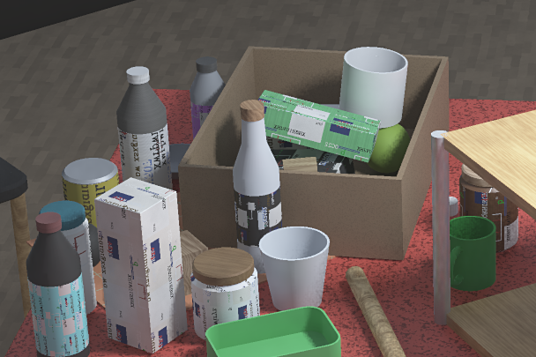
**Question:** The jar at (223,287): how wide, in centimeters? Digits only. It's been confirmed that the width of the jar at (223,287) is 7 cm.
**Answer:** 7

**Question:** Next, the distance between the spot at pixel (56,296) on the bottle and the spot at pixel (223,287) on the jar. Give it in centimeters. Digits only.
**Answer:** 18

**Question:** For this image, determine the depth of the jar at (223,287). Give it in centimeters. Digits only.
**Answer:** 228

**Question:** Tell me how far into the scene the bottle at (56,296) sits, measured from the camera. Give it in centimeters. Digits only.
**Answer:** 224

